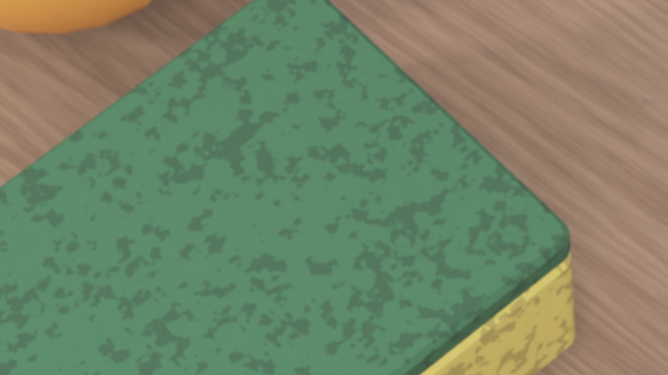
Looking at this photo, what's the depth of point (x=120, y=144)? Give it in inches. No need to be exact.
About 21 inches.
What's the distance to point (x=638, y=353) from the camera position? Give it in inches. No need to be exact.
About 21 inches.
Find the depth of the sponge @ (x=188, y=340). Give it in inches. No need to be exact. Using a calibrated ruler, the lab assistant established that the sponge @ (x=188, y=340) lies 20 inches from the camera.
20 inches.
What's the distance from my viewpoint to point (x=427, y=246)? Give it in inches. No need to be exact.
About 20 inches.
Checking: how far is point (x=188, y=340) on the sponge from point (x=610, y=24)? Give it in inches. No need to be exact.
About 4 inches.
